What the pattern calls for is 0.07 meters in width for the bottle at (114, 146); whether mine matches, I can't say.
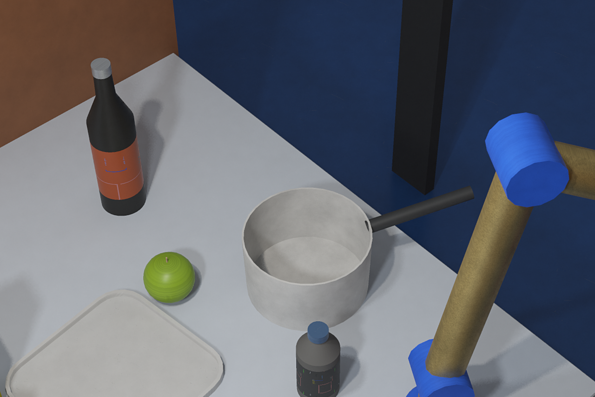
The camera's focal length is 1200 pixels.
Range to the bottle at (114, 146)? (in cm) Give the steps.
Actual size ≈ 7.4 cm
Endpoints: (90, 141), (136, 132)
Size in the image = √((136 − 90)² + (141 − 132)²) = 47 px
Distance = focal length × actual size ÷ size in the image = 1200 × 7.4 ÷ 47 = 188.9 cm
